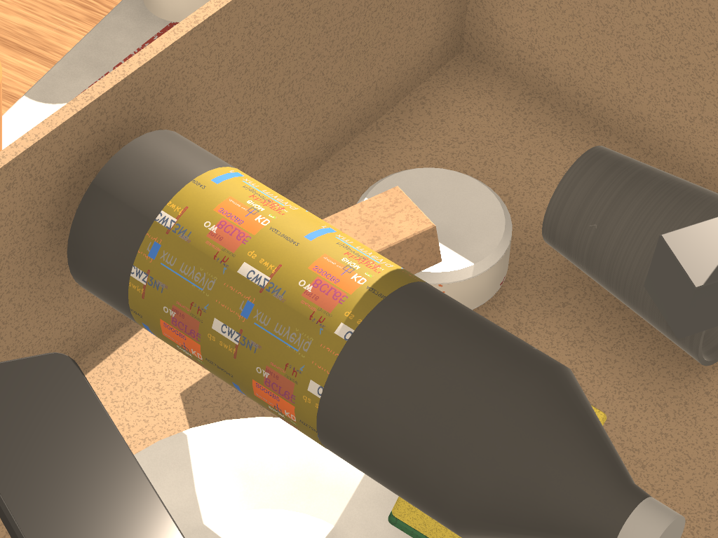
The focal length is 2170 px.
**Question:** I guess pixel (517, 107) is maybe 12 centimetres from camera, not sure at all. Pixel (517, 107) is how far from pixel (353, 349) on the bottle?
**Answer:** 35.6 centimetres.

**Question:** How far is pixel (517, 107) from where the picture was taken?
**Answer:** 126.2 centimetres.

